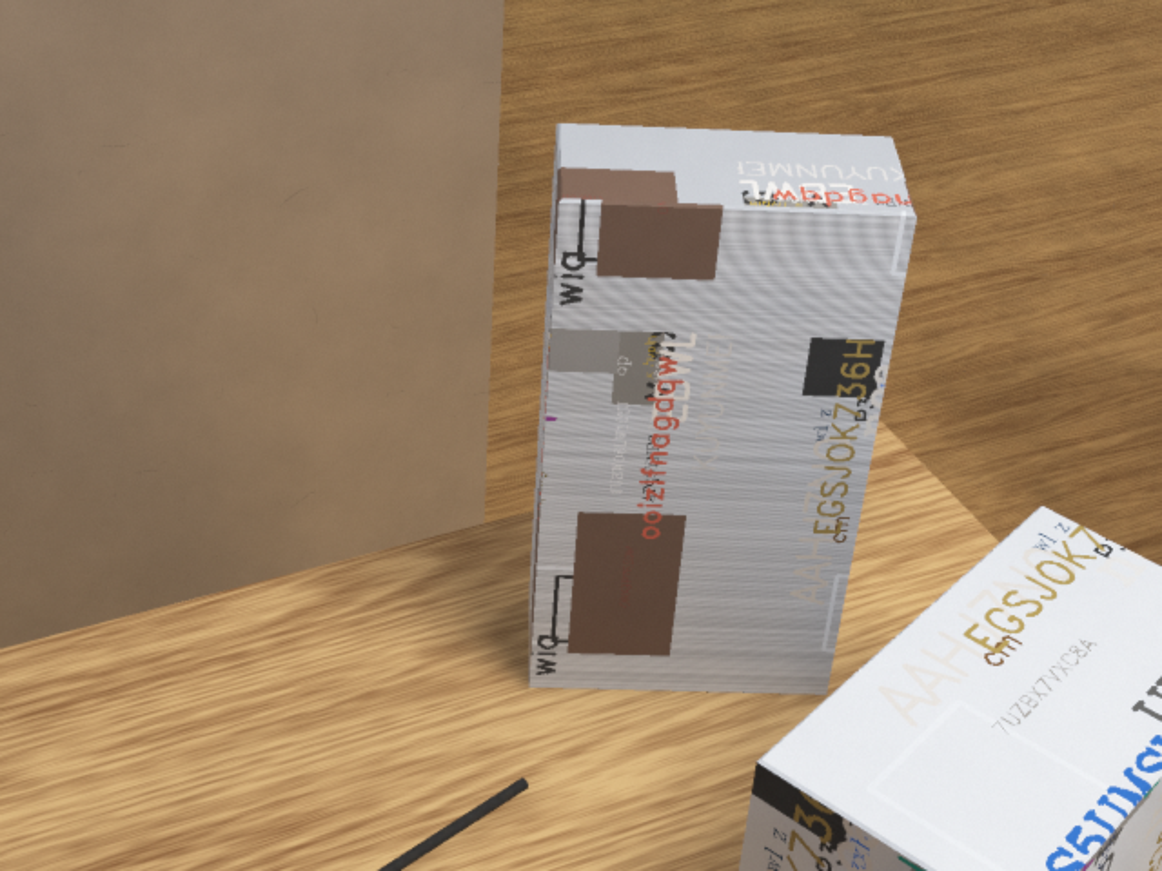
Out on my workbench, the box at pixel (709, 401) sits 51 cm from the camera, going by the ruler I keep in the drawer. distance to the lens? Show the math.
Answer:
Depth = 51.0 cm (given)
There's nothing to calculate: the depth is 51.0 cm.
